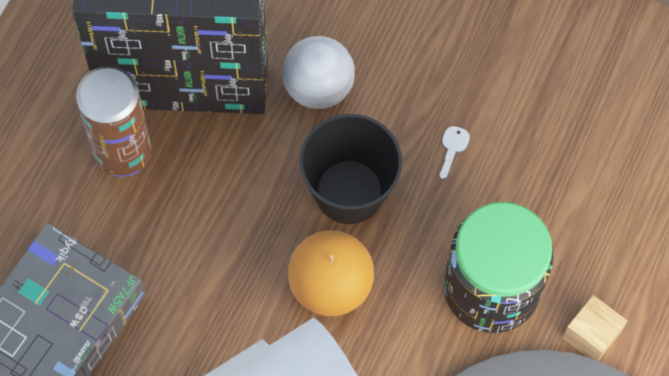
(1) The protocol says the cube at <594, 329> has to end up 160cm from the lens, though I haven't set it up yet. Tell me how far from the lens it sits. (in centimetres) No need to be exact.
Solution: 153cm
